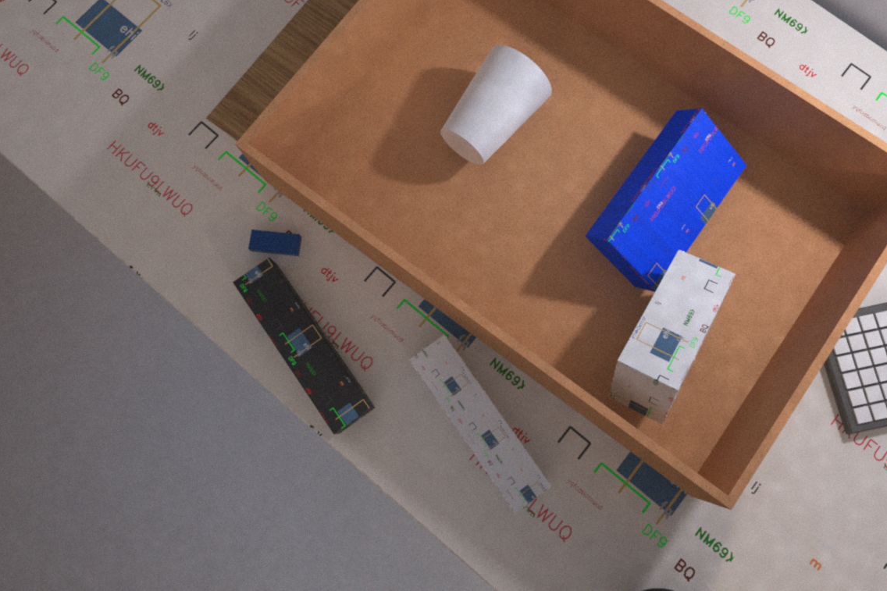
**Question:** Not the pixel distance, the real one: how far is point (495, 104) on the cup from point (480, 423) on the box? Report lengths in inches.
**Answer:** 13.6 inches.

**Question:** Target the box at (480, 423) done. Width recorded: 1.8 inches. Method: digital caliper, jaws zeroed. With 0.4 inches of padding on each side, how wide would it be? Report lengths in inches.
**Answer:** 2.6 inches.

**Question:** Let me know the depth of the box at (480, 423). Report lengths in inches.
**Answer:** 29.9 inches.

